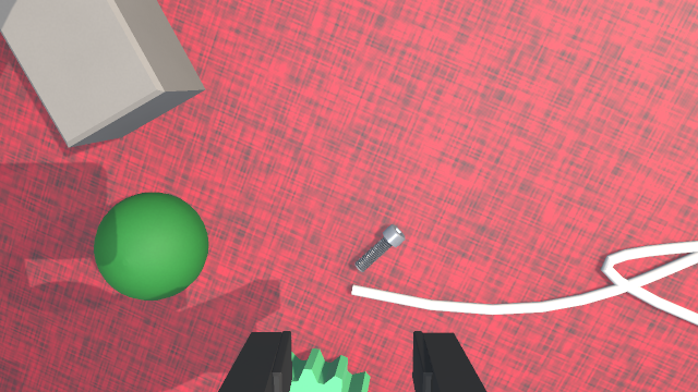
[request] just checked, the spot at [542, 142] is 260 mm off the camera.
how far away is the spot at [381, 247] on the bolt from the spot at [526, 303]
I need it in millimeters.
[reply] 75 millimeters
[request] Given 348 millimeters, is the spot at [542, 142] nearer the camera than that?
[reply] yes
